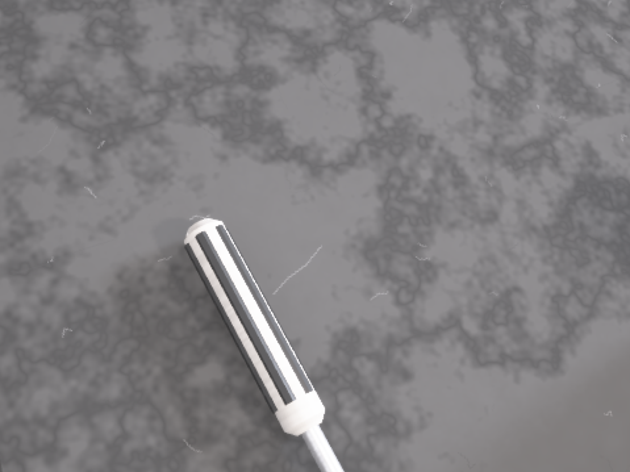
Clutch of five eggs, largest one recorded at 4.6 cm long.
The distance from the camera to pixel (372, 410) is 26 cm.
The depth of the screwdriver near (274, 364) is 24 cm.
